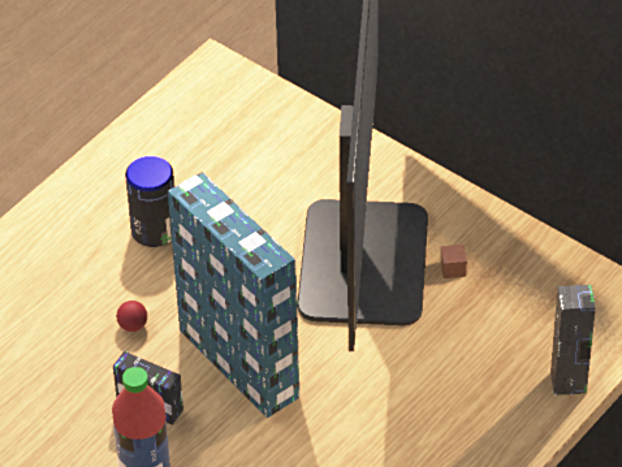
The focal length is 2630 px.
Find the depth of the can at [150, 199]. about 3.57 m
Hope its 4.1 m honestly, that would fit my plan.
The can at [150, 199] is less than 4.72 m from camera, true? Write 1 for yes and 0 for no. 1
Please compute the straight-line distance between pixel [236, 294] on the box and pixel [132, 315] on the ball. about 0.24 m
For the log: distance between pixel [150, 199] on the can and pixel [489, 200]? about 0.49 m
